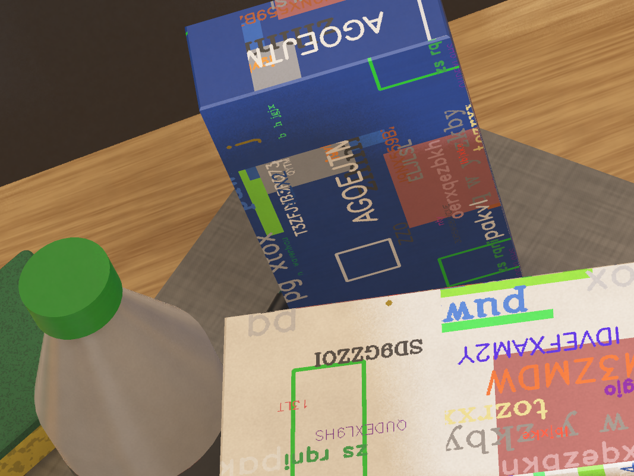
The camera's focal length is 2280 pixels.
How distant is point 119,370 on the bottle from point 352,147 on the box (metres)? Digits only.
0.124
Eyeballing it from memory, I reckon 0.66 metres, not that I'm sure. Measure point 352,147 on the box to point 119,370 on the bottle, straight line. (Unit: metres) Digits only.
0.124
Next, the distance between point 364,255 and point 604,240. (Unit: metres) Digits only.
0.123
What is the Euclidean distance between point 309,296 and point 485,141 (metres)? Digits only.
0.141
